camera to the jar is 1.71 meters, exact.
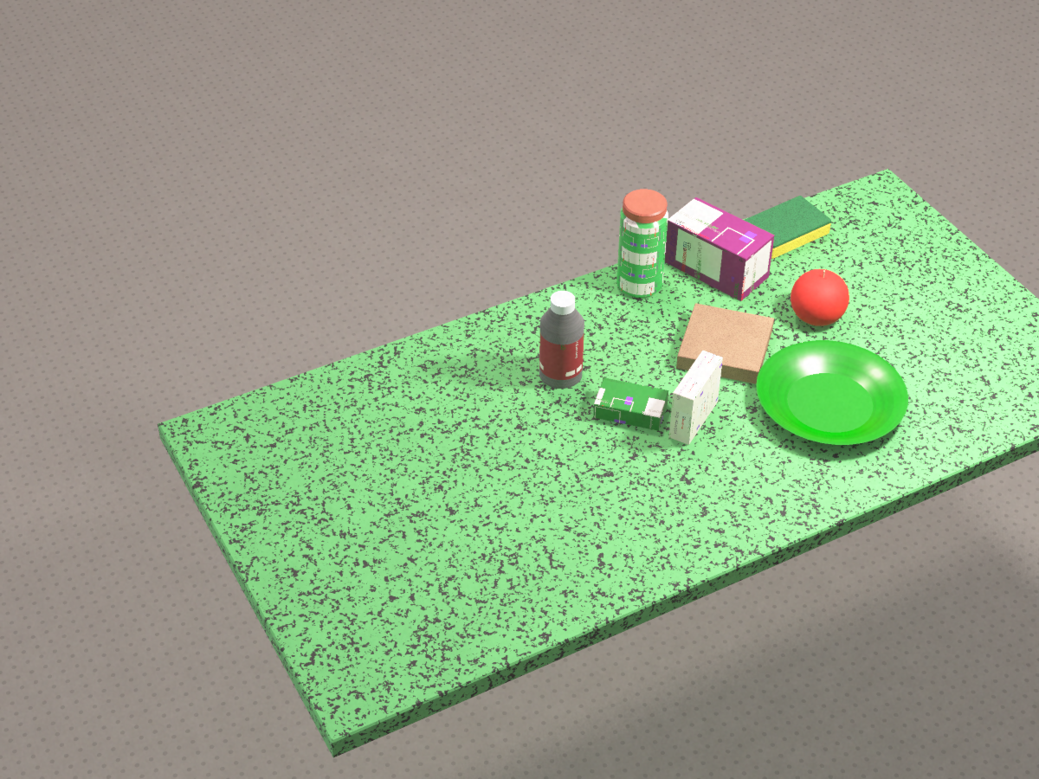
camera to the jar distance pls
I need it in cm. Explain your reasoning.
Depth = 171.0 cm, as given
There's nothing to calculate: the depth is 171.0 cm.
